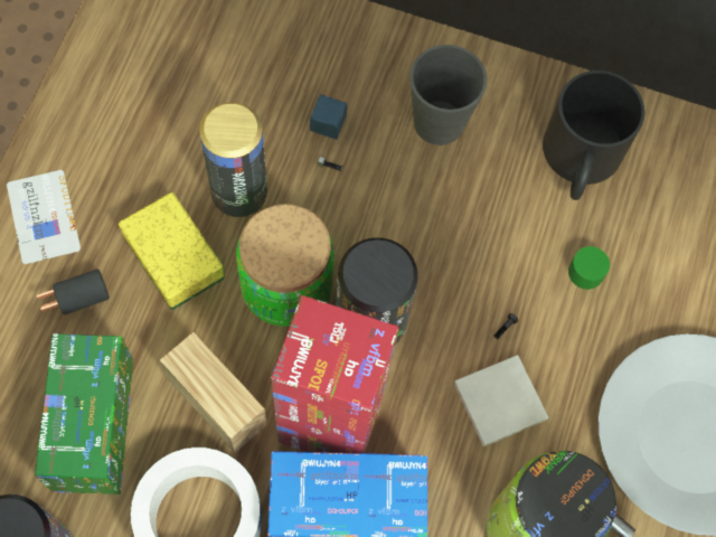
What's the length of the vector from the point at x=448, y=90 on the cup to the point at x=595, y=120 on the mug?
~150mm

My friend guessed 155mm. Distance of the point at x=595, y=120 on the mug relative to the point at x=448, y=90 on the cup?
~150mm

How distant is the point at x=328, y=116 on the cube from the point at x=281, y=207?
~150mm

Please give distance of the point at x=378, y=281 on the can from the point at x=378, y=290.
~8mm

